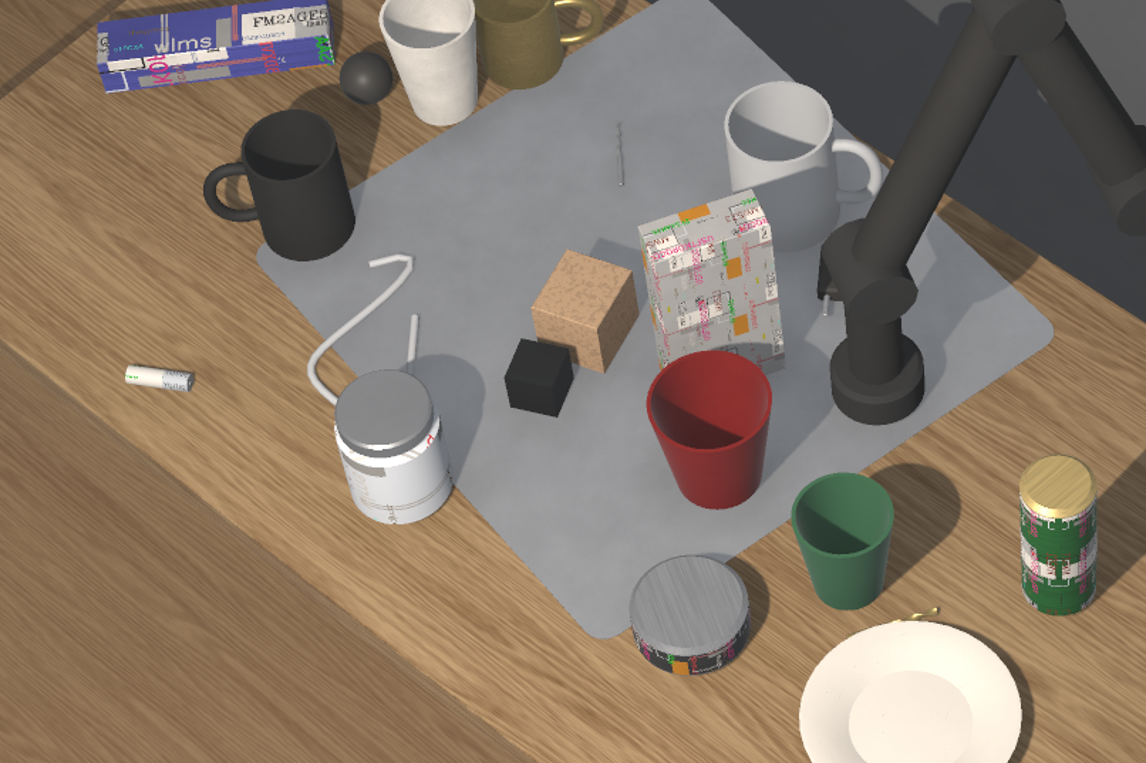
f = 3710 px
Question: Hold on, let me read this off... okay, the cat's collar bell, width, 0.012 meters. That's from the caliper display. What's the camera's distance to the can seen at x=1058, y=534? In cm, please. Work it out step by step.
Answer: Actual span: about 5.1 cm
Edge pixels: (1021, 535), (1095, 535)
Span in pixels = 1095 - 1021 = 74 px
Depth = focal length * actual span / span in pixels = 3710 * 5.1 / 74 = 255.7 cm
